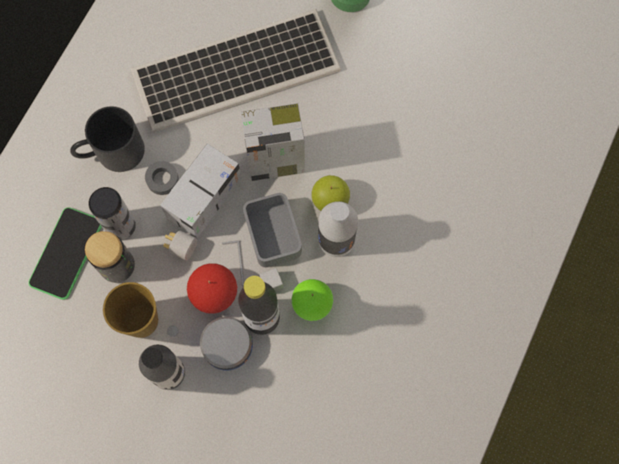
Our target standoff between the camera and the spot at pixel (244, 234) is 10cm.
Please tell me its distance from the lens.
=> 157cm.
